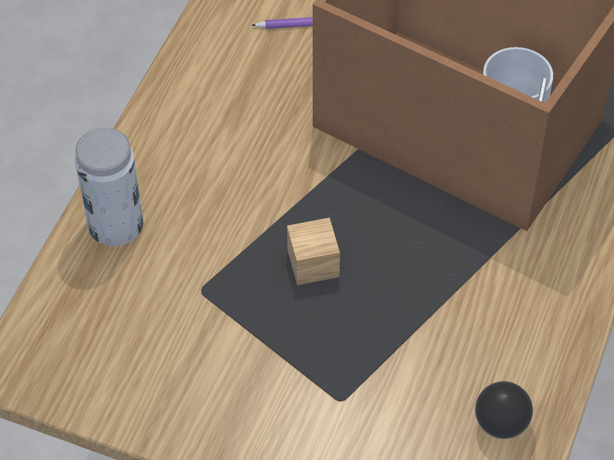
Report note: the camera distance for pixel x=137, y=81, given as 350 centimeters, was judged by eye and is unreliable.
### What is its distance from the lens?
Roughly 299 centimeters.

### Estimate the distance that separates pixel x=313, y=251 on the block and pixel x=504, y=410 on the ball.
Roughly 29 centimeters.

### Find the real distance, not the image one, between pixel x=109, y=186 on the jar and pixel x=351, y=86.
Roughly 31 centimeters.

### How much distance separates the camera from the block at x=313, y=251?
Roughly 184 centimeters.

